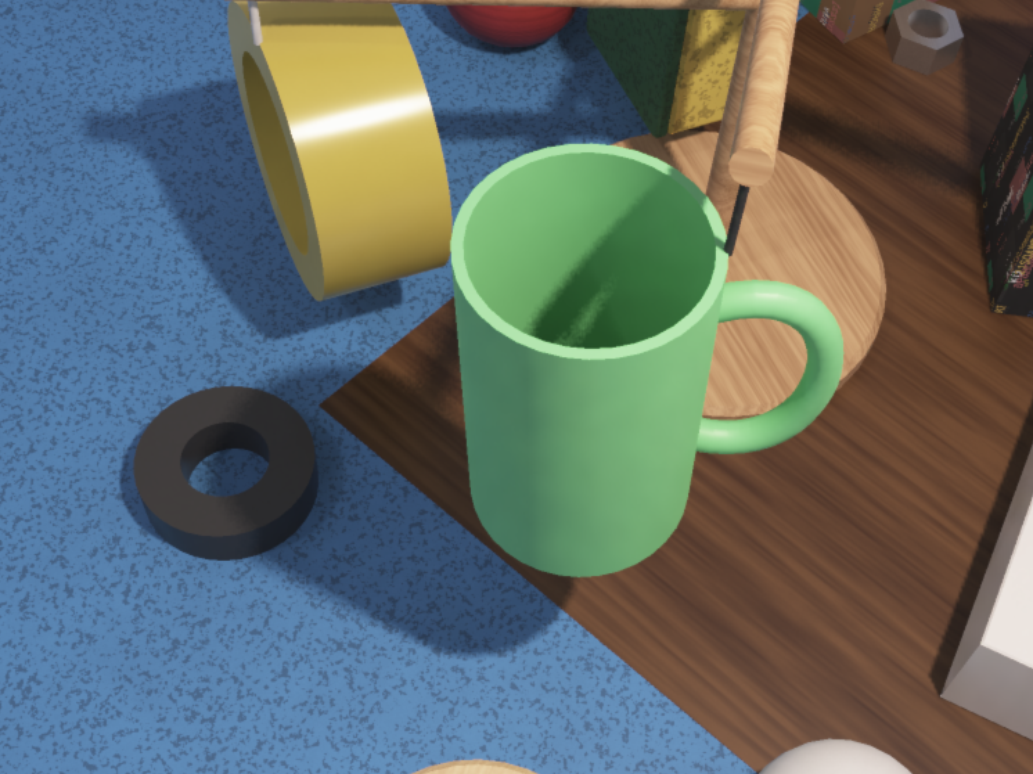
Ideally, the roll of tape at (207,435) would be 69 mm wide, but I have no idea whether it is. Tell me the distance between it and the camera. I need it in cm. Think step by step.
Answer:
Real size ~ 6.3 cm
Opposite edges: (139, 495), (314, 451)
Apparent size = sqrt((314 - 139)**2 + (495 - 451)**2) = 180 px
Focal length ~ 1430 px
Depth = focal length * real size / apparent size = 1430 * 6.3 / 180 = 50.0 cm
